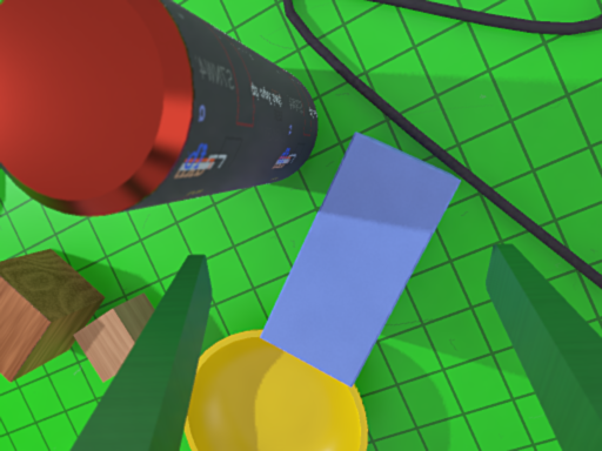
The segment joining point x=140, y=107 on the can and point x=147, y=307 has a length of 18 cm.
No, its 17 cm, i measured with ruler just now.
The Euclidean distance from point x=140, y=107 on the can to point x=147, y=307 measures 17 cm.
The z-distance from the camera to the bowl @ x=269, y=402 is 24 cm.
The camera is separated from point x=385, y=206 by 16 cm.
